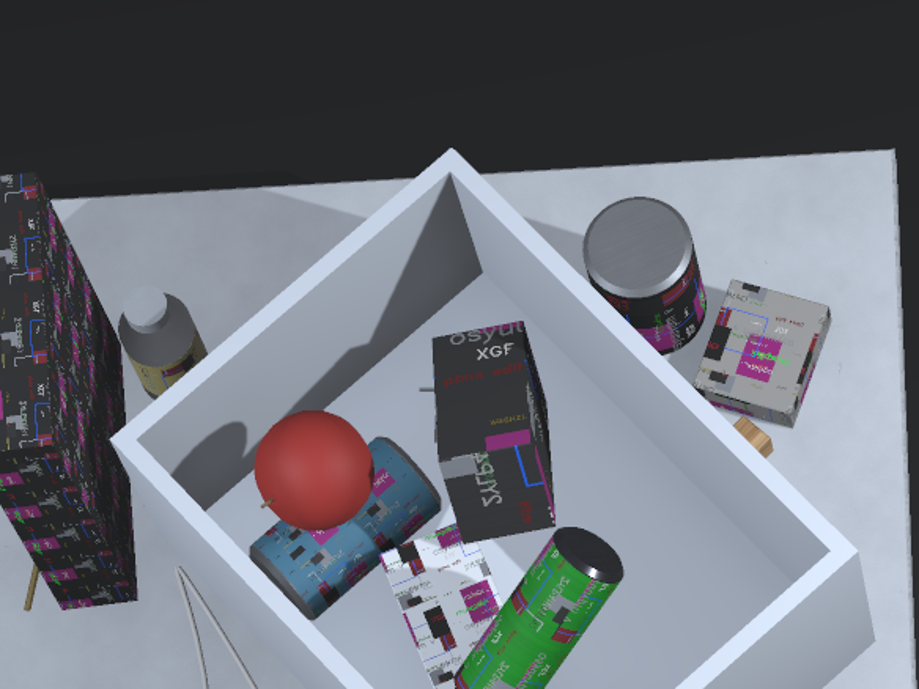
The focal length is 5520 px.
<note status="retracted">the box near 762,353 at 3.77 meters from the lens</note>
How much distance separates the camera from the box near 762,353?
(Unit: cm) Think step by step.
Actual size ≈ 7.4 cm
Opposite edges: (712, 334), (813, 371)
Size in pixels = √((813 − 712)² + (371 − 334)²) = 108 px
Distance = focal length × actual size / size in pixels = 5520 × 7.4 / 108 = 378.2 cm
